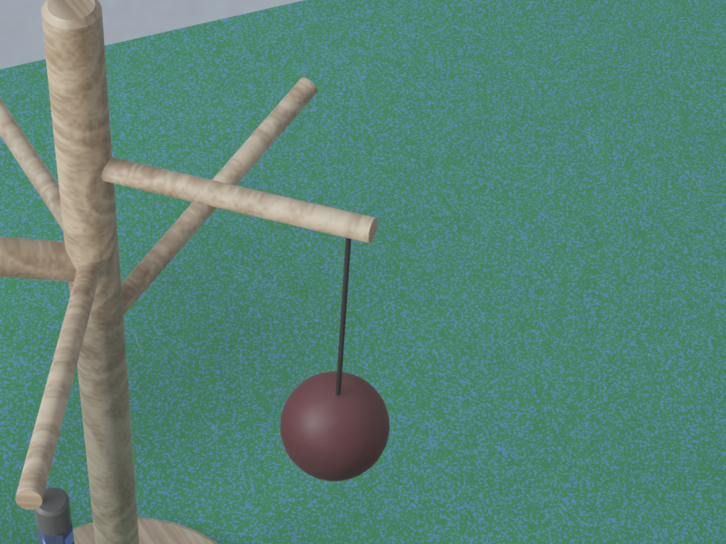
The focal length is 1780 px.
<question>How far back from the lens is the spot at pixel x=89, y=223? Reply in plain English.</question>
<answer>Its depth is about 60 centimetres.</answer>
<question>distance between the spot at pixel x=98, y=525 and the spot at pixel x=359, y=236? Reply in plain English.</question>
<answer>Roughly 23.2 centimetres in a straight line.</answer>
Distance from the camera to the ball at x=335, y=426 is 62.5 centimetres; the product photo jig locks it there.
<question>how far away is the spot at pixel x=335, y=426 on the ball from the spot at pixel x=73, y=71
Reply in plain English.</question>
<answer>16 centimetres</answer>
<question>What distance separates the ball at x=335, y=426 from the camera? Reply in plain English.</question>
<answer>It's 62.5 centimetres, as stated.</answer>
